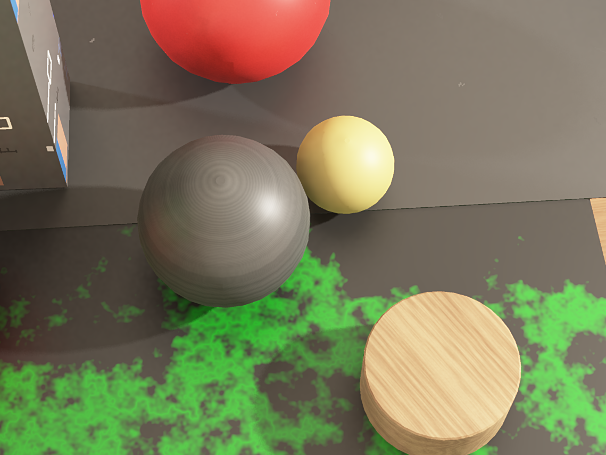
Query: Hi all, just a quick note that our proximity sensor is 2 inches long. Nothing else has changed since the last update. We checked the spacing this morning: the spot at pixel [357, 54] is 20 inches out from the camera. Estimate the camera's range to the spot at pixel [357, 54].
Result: 20 inches
